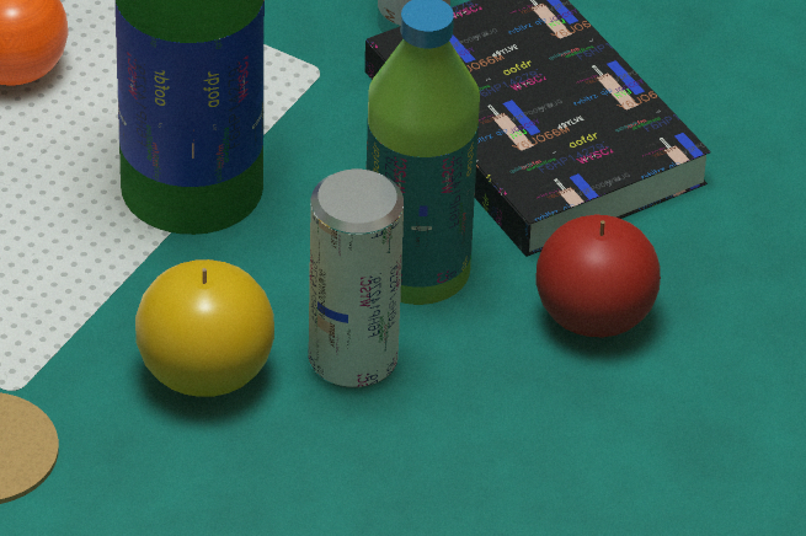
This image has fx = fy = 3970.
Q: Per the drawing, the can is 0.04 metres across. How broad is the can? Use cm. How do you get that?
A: Real size = 4.0 cm (your figure)
So the width is 4.0 cm.
